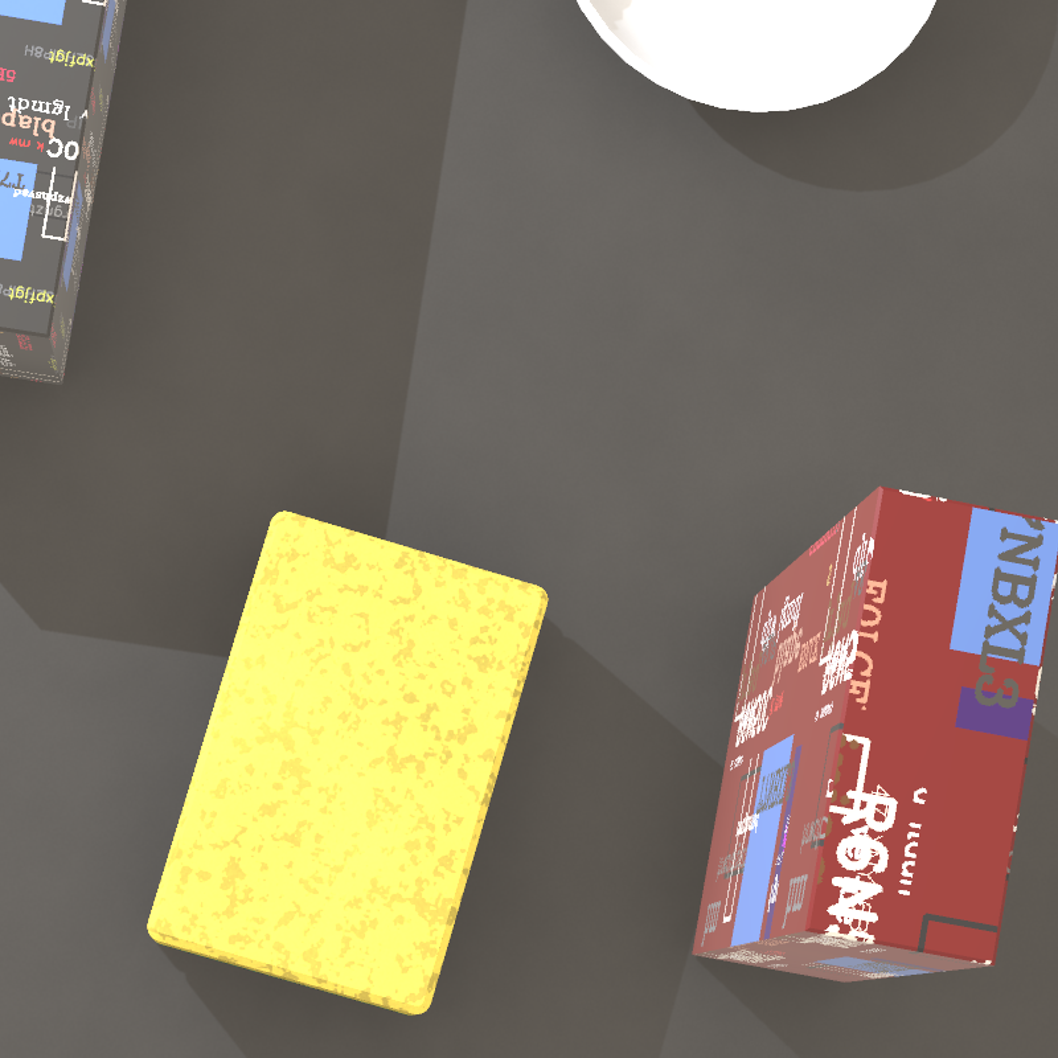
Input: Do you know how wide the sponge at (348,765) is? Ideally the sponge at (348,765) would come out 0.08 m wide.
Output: 0.07 m.
